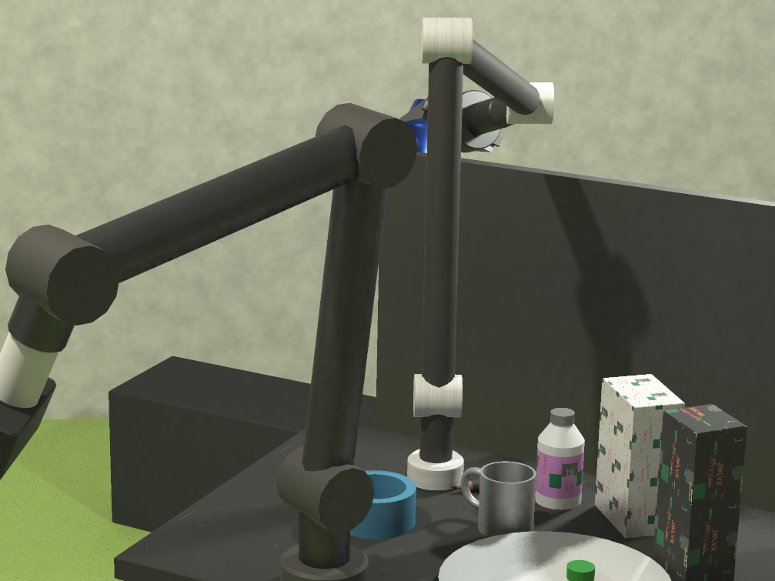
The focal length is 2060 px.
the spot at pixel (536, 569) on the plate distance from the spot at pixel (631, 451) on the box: 19 centimeters.
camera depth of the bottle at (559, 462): 258 centimeters.
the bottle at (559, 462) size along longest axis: 13 centimeters.
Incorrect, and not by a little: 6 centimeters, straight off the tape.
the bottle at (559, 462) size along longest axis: 6 centimeters.
